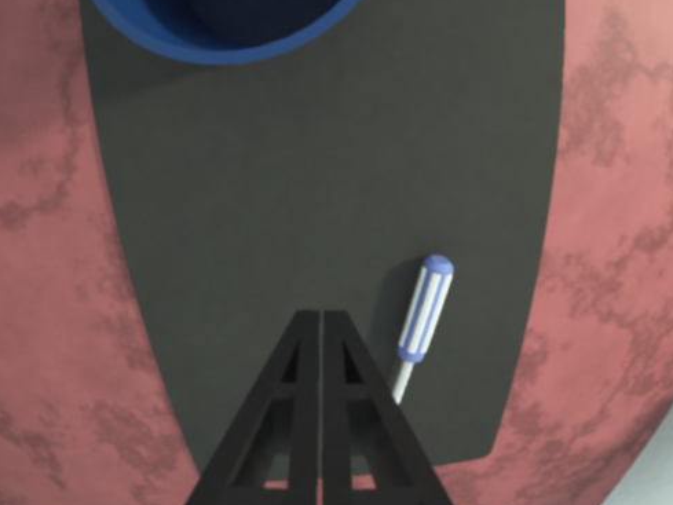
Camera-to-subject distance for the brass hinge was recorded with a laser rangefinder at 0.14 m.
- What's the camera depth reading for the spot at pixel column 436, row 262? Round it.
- 0.22 m
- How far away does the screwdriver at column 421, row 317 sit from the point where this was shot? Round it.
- 0.23 m
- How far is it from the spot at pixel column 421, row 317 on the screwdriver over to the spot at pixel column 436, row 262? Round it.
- 0.03 m
